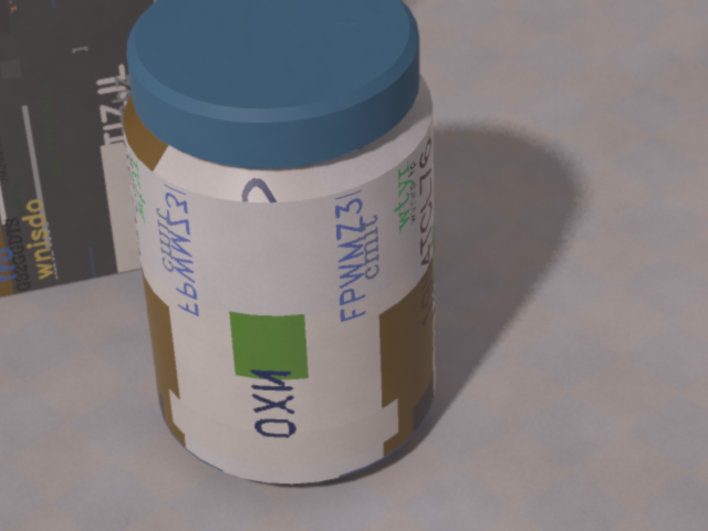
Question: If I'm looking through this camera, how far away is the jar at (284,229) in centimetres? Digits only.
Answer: 40.3

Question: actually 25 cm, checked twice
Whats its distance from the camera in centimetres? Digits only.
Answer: 25

